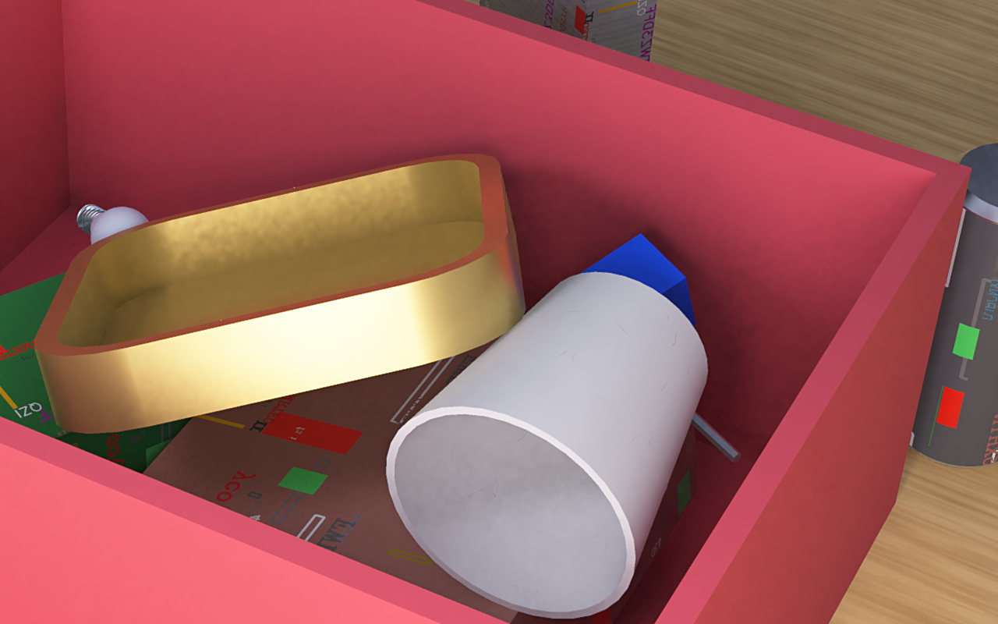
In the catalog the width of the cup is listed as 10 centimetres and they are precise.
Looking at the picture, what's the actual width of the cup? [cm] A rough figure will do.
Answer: 10 centimetres
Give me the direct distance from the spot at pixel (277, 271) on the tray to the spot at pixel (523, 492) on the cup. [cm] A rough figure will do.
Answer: 20 centimetres
